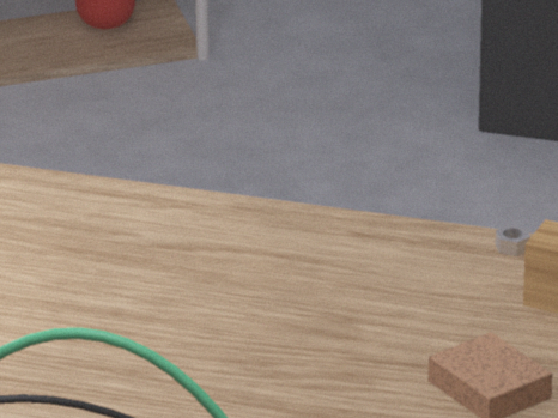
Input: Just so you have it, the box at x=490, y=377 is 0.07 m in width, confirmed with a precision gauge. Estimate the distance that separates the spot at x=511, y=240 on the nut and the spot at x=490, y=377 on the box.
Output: 0.2 m
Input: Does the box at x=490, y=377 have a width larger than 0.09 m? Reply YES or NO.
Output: NO
